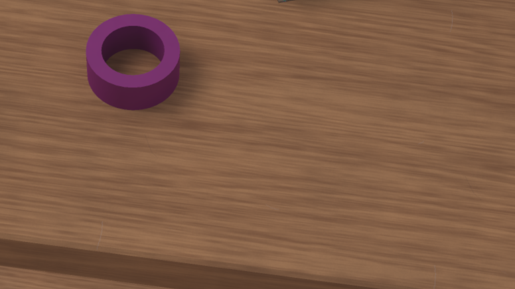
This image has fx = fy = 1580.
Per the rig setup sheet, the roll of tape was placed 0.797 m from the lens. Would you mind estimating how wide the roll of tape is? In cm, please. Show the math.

Depth ~ 79.7 cm (as stated)
Edges: (86, 61), (179, 61)
Span in pixels = 179 - 86 = 93 px
Actual span = depth * span in pixels / focal length = 79.7 * 93 / 1580 = 4.7 cm
